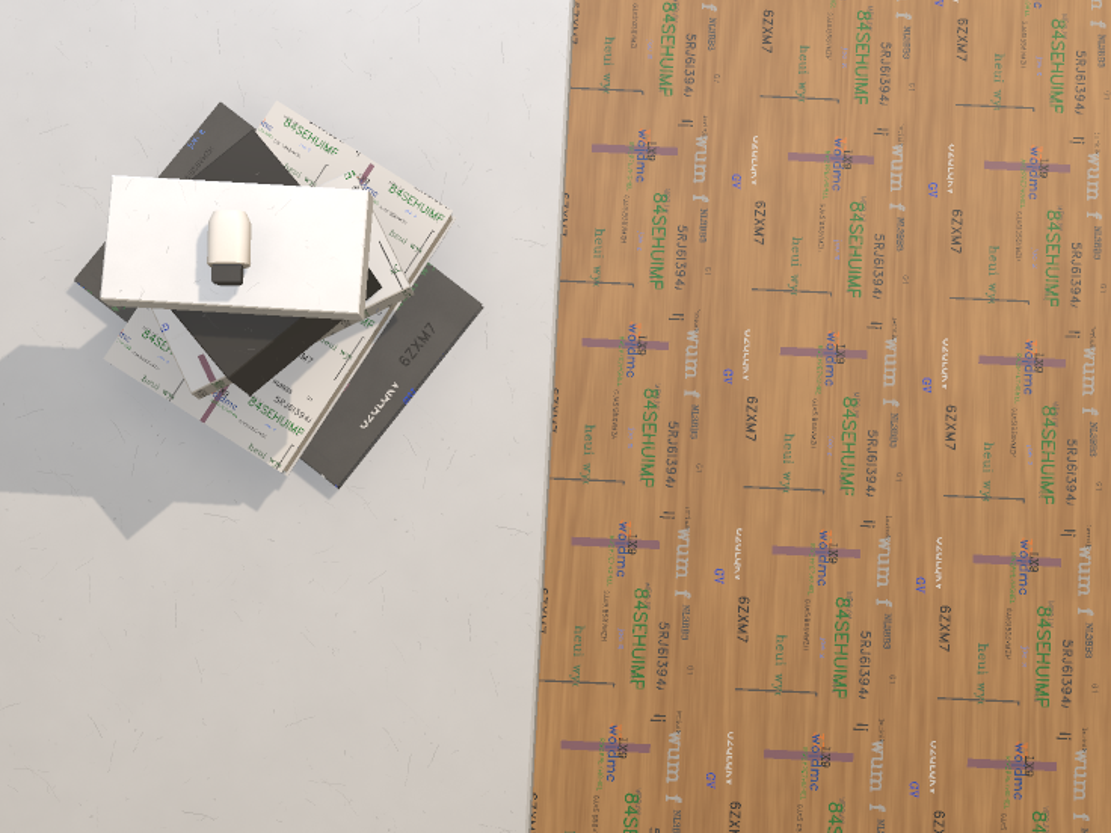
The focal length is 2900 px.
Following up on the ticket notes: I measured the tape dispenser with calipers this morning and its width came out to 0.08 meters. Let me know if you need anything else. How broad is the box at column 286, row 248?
~0.07 meters
